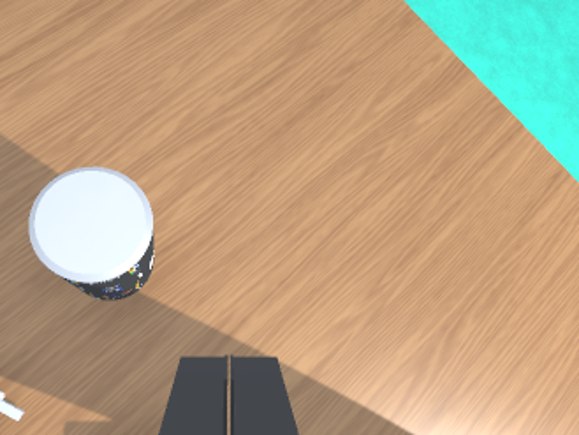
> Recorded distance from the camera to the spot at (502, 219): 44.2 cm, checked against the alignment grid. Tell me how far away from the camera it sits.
44.2 cm
